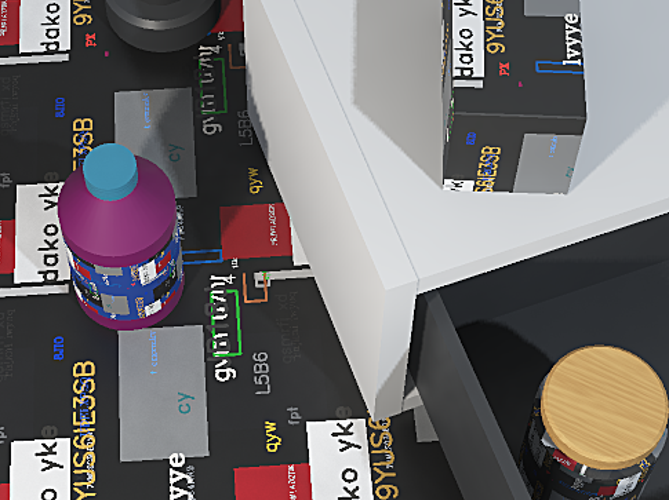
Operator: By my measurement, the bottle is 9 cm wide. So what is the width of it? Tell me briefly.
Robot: 9 cm
